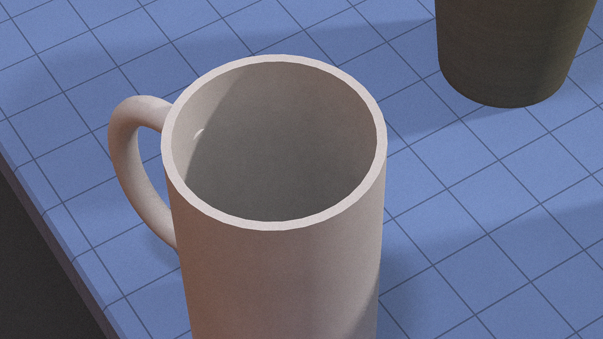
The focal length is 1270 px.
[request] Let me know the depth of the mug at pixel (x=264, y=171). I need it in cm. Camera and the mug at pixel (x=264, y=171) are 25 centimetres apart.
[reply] 25 centimetres.
